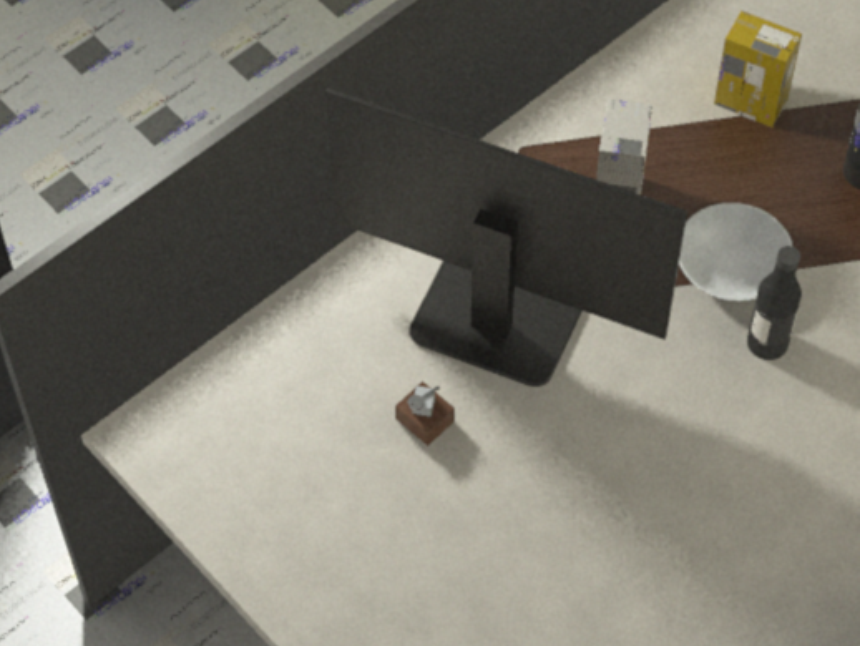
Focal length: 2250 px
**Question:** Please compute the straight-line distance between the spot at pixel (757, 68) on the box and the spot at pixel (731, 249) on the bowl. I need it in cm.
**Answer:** 27cm.

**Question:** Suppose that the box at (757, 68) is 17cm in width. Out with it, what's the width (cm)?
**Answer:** 17cm.

